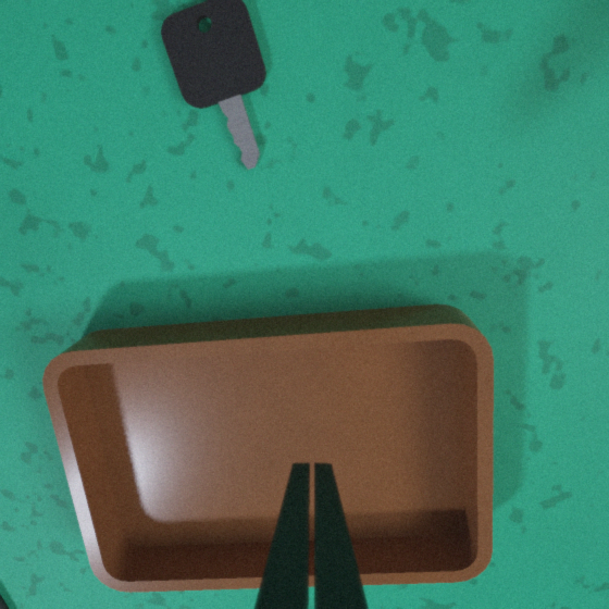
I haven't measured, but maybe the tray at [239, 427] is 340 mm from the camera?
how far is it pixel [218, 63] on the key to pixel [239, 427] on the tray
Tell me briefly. Somewhere around 106 mm.
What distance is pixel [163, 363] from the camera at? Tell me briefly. About 156 mm.
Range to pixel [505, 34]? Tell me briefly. About 127 mm from the camera.
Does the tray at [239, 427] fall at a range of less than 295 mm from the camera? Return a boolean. True
